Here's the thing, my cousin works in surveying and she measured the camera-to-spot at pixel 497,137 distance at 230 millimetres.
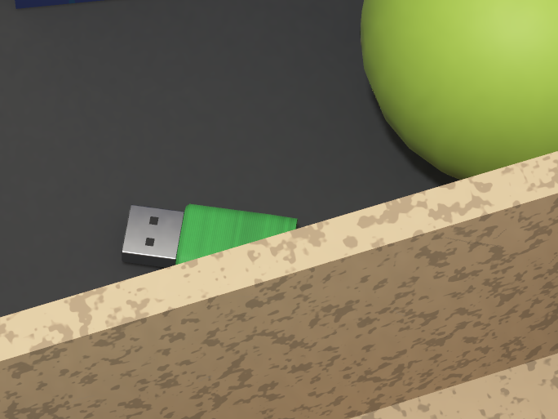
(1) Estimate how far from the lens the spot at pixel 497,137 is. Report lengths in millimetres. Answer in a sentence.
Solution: It's 230 millimetres.
